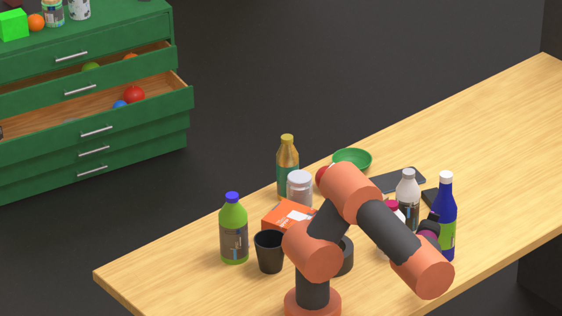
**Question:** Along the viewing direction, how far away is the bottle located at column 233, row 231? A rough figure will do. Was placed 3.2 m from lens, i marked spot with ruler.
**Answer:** 3.2 m

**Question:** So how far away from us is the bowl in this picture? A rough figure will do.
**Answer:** 3.6 m

